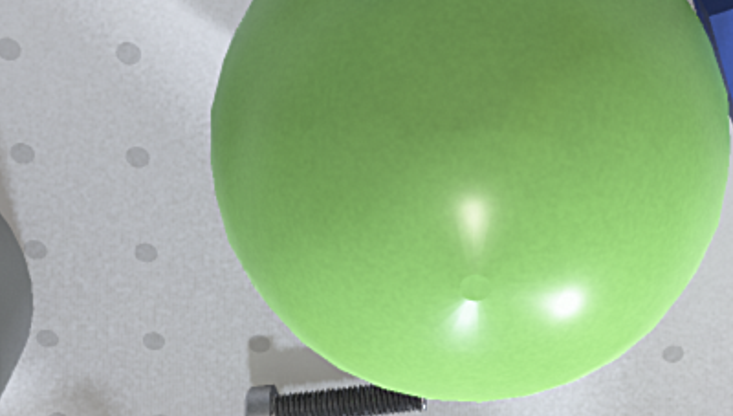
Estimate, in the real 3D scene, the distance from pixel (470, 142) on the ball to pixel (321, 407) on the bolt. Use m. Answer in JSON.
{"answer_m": 0.103}
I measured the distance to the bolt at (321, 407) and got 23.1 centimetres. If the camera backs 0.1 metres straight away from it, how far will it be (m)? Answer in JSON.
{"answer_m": 0.331}
